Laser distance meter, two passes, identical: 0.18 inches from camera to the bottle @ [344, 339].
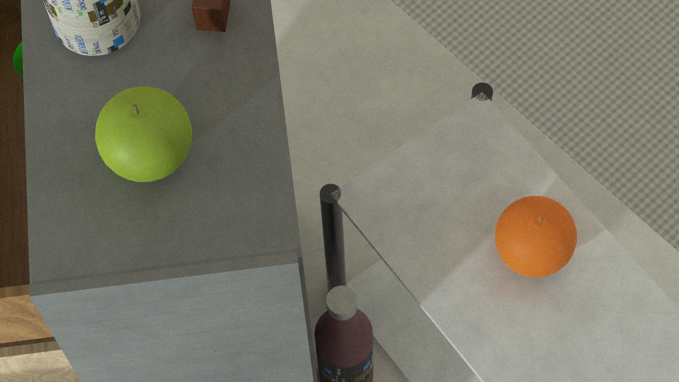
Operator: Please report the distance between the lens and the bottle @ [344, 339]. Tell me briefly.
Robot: Roughly 55.7 inches. The 0.18 inches figure must have the wrong number or unit.
